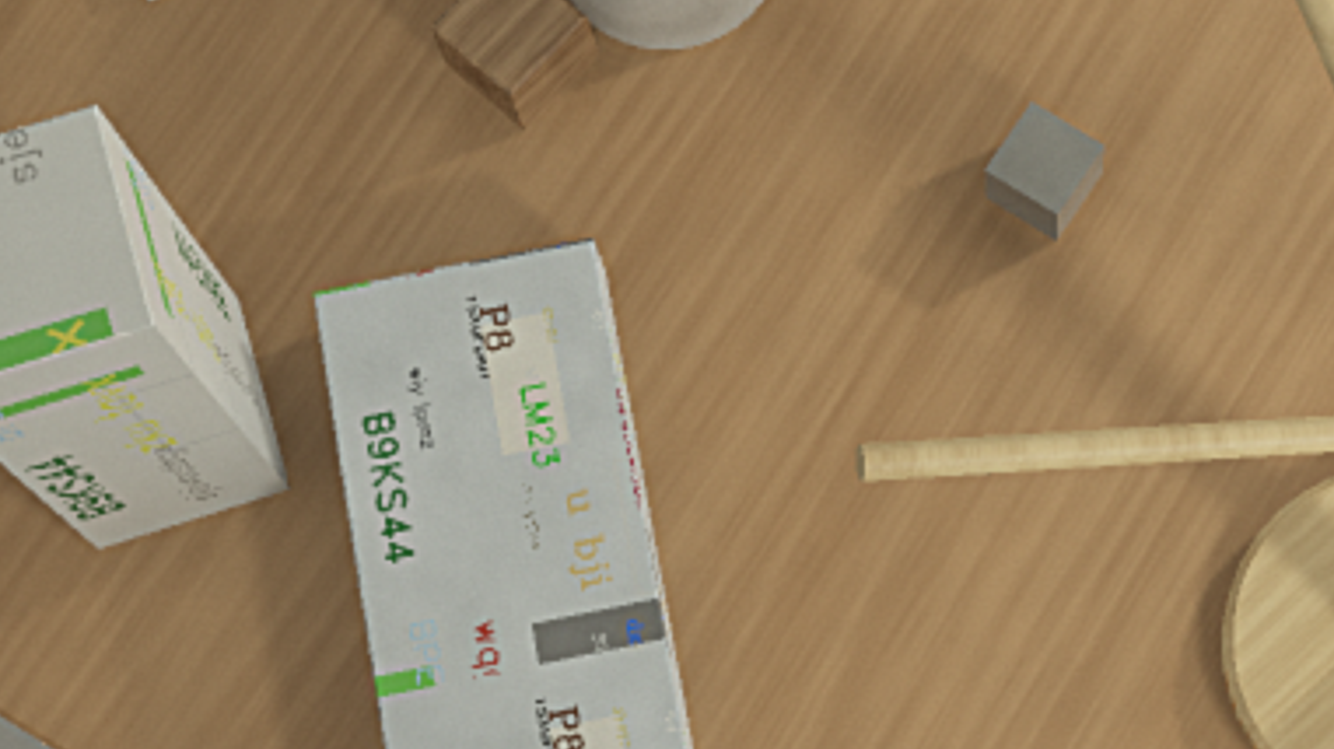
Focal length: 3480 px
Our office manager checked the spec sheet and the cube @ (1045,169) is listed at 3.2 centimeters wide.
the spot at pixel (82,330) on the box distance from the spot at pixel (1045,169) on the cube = 33.6 centimeters
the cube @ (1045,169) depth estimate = 116.9 centimeters
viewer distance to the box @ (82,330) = 97.8 centimeters
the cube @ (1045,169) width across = 3.2 centimeters
